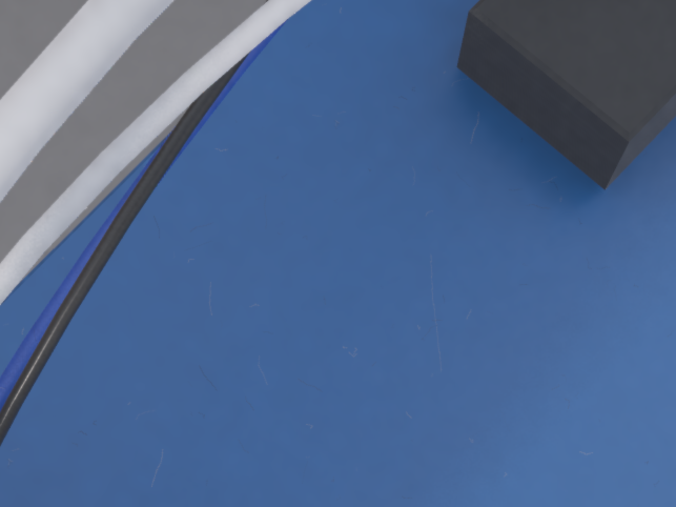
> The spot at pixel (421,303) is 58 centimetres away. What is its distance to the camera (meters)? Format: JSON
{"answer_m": 0.58}
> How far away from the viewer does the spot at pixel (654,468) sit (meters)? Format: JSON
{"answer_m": 0.56}
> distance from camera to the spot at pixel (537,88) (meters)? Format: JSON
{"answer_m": 0.574}
